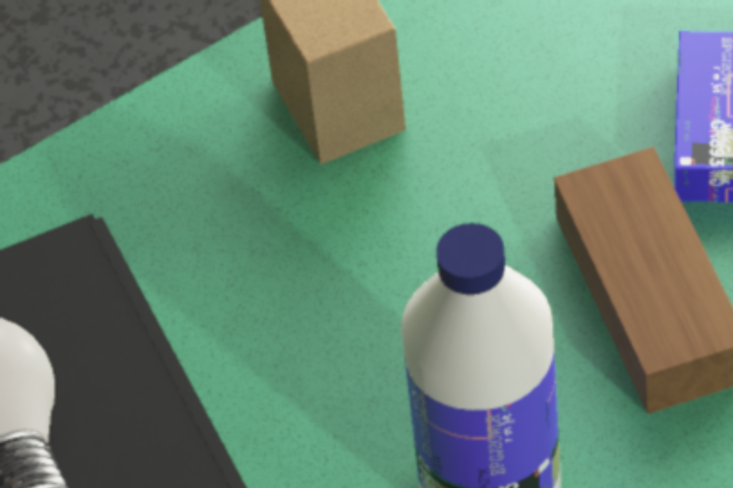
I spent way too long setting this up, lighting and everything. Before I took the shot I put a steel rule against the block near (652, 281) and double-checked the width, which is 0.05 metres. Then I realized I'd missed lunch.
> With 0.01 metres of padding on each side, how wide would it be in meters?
0.07 metres
